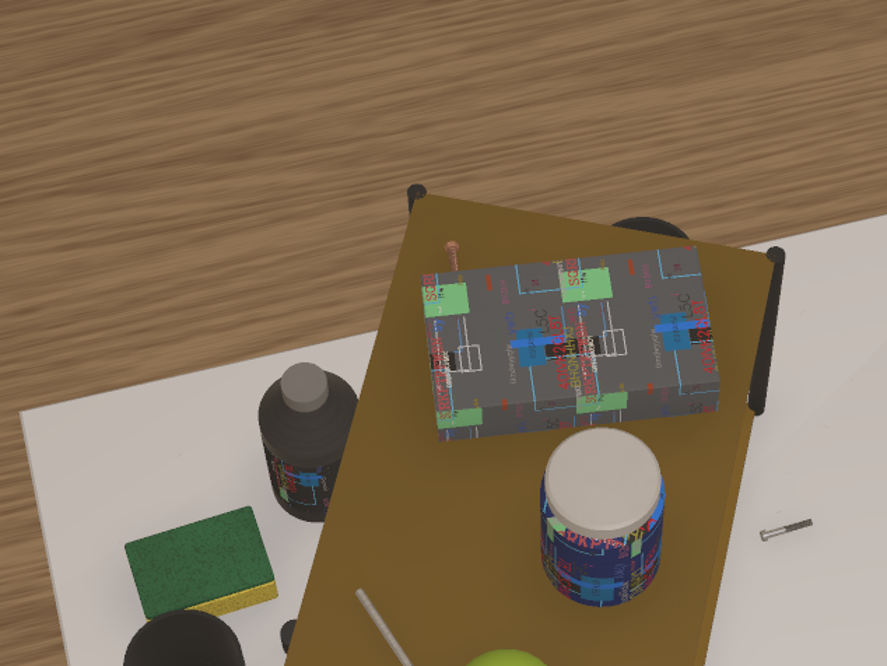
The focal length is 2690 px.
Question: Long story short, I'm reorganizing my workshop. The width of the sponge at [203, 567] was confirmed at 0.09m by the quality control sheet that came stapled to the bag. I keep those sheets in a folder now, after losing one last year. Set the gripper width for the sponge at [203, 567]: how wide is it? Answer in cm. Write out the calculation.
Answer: True size: about 9.0 cm (given)
No estimate is needed, so the answer is 9.0 cm.
